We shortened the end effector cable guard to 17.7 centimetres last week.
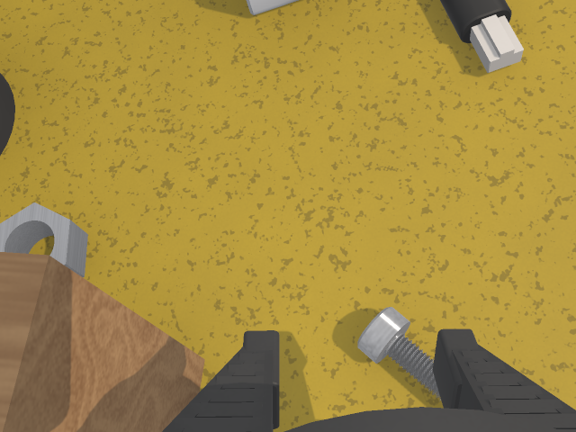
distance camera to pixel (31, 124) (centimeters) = 24.9
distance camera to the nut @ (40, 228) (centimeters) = 22.3
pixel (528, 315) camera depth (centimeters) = 19.4
